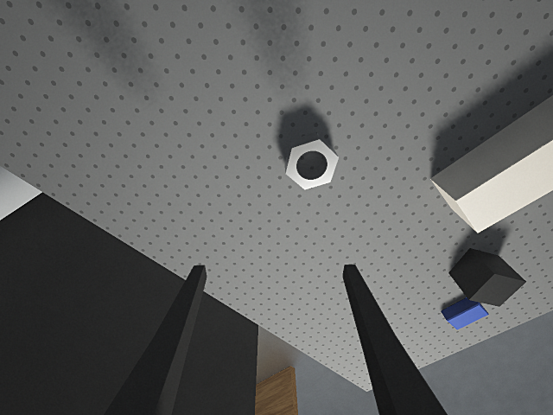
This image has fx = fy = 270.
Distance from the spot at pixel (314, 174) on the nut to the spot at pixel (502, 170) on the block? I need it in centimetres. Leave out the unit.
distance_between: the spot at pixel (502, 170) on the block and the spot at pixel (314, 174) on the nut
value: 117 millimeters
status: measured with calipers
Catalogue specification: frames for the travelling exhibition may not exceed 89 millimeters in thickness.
11.7
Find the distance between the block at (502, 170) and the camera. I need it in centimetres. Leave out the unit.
17.1
